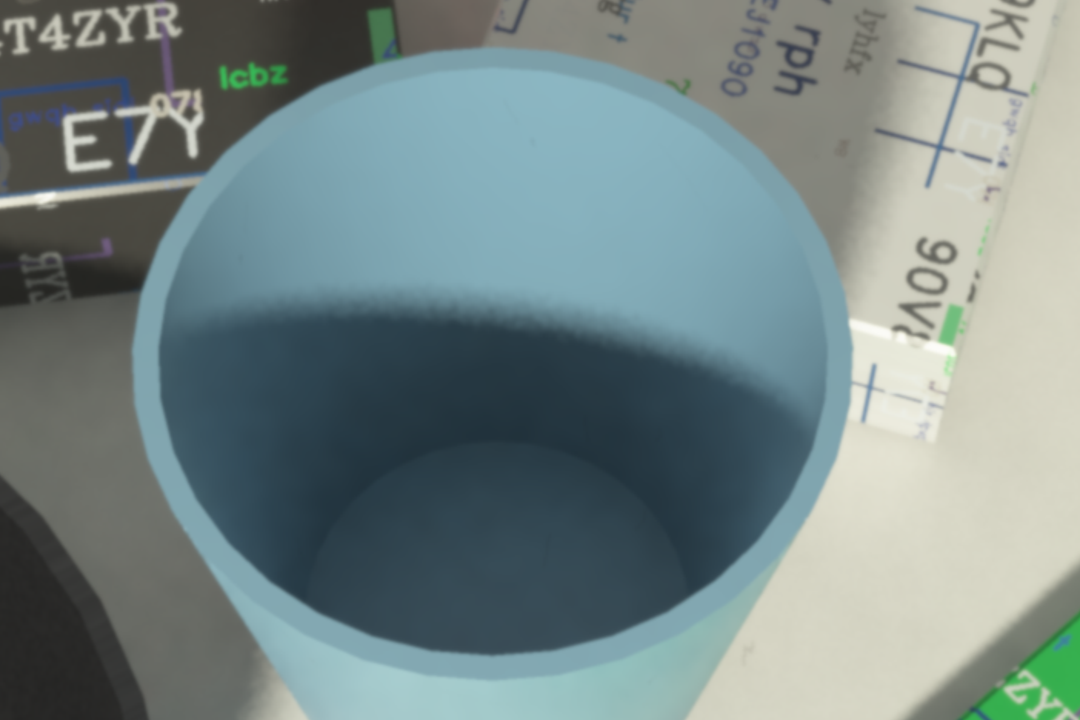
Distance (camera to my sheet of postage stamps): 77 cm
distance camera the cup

I'd say 45.1 cm.

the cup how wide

Close to 8.3 cm.

